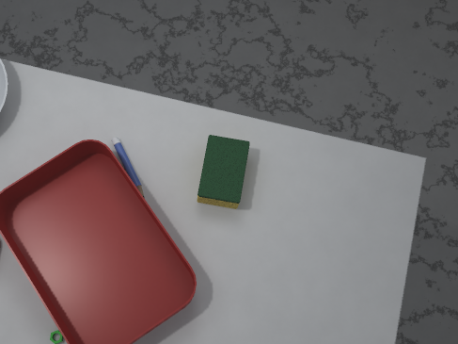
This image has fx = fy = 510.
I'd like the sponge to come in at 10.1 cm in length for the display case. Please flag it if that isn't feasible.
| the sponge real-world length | 9.6 cm |
